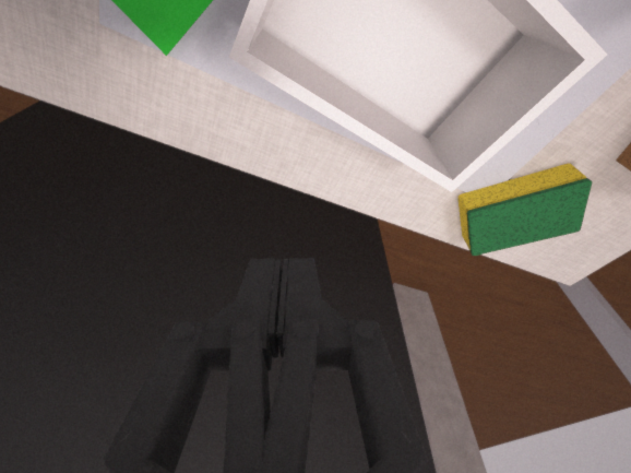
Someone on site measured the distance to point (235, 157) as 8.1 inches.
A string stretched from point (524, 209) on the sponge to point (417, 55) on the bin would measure 5 inches.
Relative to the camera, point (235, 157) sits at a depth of 8.1 inches.
